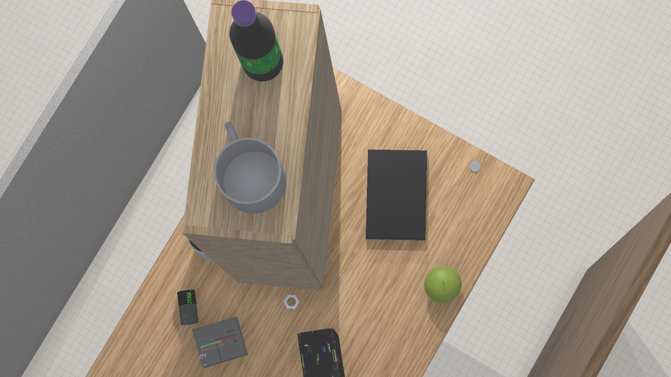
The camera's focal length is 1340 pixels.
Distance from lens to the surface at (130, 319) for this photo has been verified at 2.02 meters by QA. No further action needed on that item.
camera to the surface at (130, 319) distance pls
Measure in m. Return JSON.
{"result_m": 2.02}
